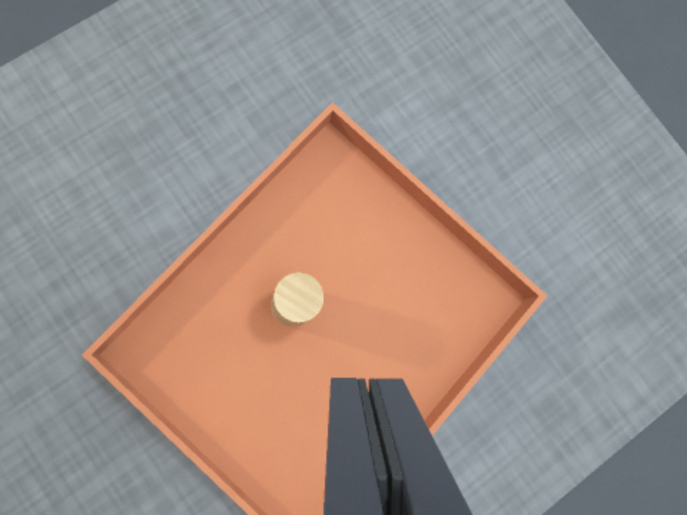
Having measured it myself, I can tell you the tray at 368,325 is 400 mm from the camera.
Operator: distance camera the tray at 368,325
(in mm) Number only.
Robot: 400
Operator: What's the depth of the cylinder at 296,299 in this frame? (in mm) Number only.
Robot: 341
